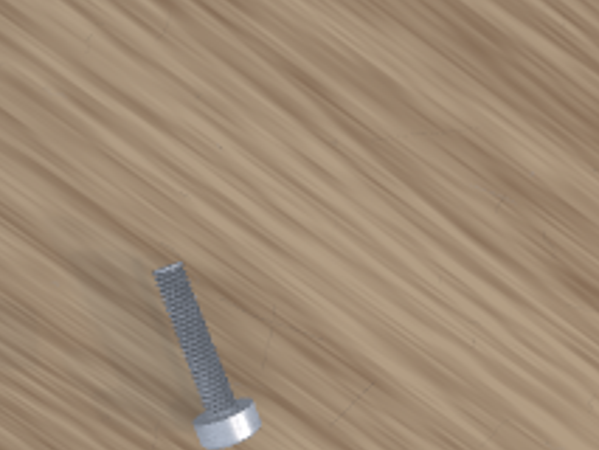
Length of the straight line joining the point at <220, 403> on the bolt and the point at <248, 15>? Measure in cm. 11.1 cm
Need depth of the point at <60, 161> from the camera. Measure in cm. 24.7 cm
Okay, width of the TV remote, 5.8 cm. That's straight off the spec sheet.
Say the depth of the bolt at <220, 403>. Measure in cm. 24 cm
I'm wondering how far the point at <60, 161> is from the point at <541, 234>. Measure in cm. 14.2 cm
